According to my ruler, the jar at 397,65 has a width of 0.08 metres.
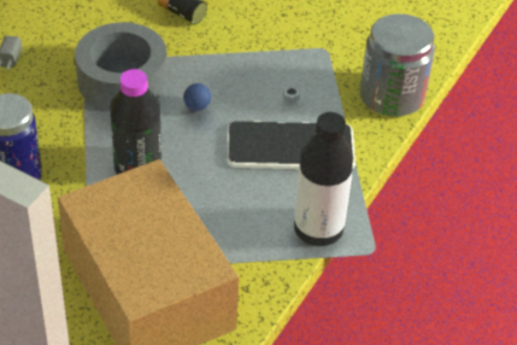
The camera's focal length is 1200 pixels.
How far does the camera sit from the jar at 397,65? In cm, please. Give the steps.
Actual size: about 8.0 cm (as stated)
Edges: (364, 60), (430, 69)
Size in pixels = sqrt((430 - 364)^2 + (69 - 60)^2) = 67 px
Distance = focal length * actual size / size in pixels = 1200 * 8.0 / 67 = 143.3 cm
